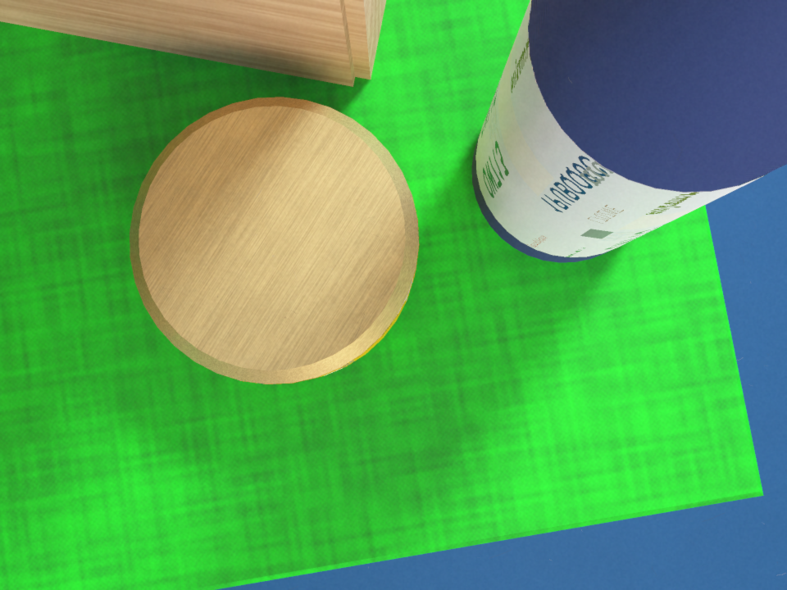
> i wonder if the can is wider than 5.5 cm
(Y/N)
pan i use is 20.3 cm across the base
Y
